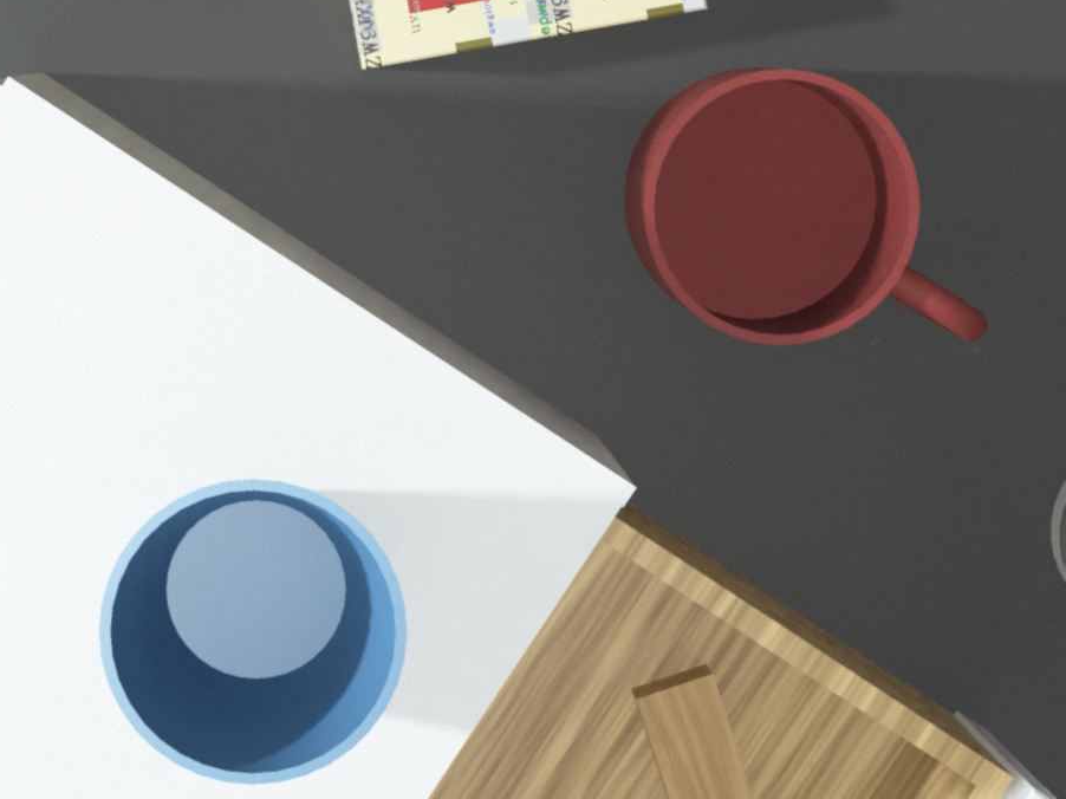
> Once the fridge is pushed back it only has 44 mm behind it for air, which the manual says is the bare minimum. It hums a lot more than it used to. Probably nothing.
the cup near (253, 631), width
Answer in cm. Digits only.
8
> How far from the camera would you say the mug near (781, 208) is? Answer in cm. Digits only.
130.3
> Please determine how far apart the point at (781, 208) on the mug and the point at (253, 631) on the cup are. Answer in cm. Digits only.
25.4
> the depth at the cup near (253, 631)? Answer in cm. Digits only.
115.6
